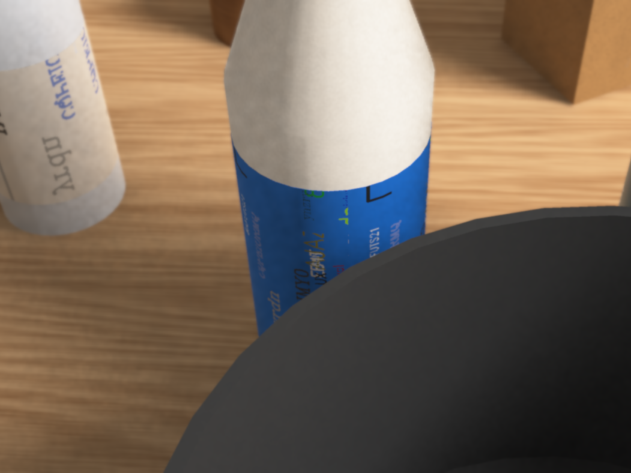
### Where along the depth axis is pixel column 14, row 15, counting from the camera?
270 mm

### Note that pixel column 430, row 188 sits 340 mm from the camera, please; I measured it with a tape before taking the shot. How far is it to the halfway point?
170 mm

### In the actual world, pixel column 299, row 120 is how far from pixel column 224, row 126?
180 mm

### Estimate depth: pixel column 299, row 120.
194 mm

